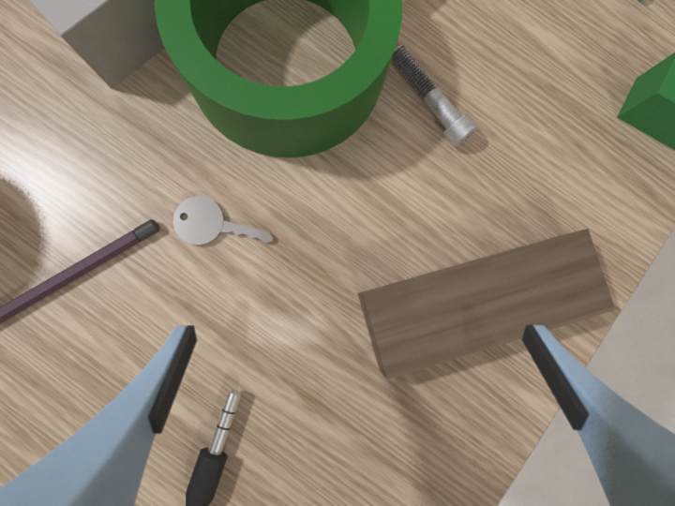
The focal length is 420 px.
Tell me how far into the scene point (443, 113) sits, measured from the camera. approximately 0.217 m
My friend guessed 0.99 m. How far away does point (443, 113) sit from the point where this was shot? approximately 0.217 m
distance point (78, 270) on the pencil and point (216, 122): approximately 0.097 m
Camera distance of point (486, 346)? approximately 0.196 m
